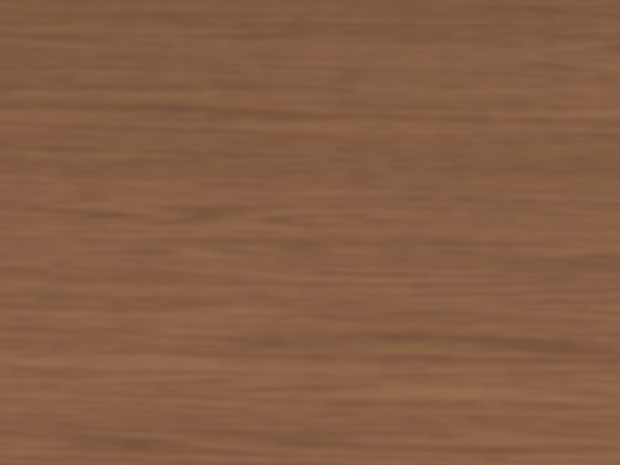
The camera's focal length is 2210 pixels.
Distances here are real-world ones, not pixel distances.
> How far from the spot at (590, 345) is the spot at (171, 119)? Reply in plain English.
roughly 0.6 m
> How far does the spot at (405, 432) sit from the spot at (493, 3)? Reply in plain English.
Around 0.9 m.
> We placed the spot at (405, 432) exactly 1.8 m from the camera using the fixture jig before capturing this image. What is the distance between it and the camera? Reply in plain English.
No need to estimate: it's 1.8 m.
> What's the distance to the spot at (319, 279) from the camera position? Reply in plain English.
That's 2 m.
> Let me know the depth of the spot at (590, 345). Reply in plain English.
The depth is 1.9 m.
